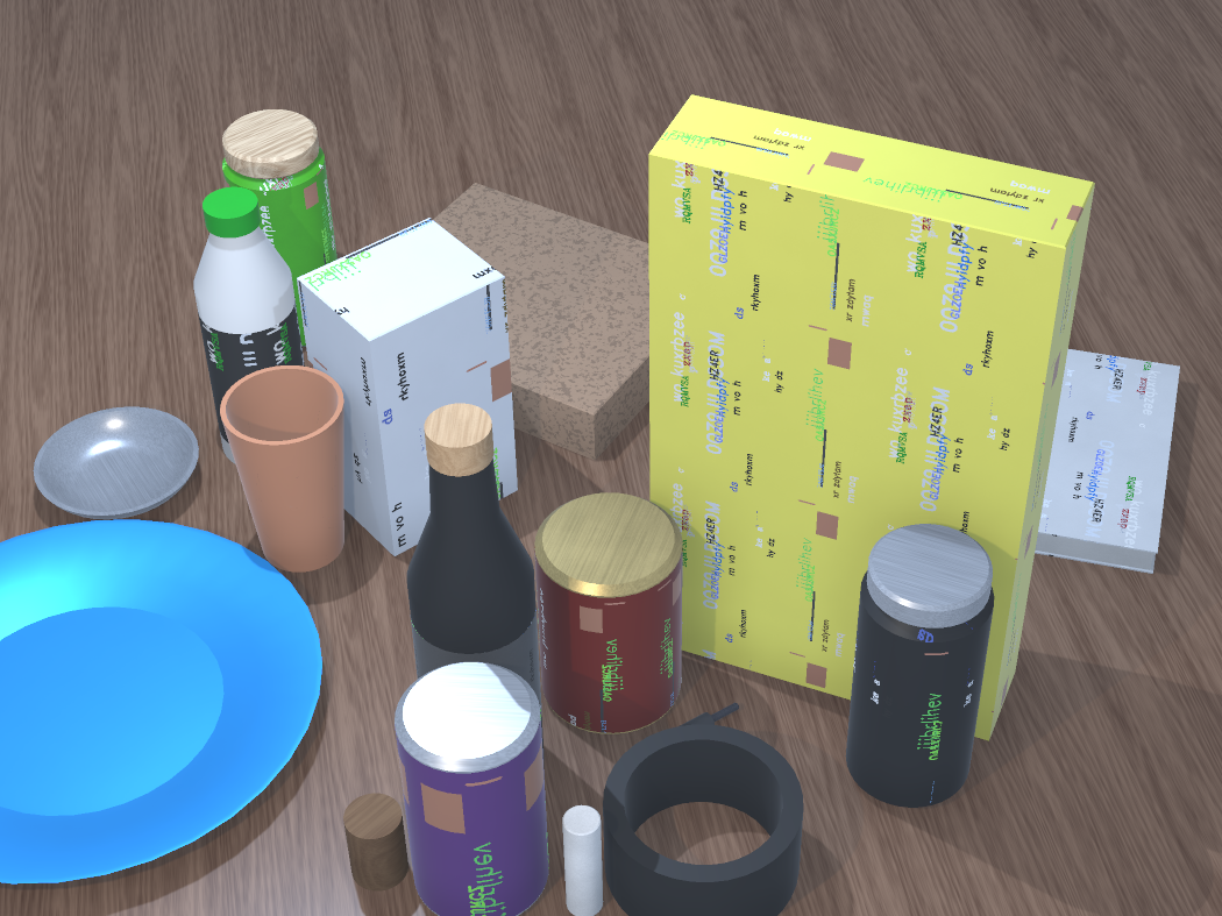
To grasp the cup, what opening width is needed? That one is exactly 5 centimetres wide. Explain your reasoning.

Actual span = 5.0 cm (your figure)
There's nothing to calculate: the width is 5.0 cm.
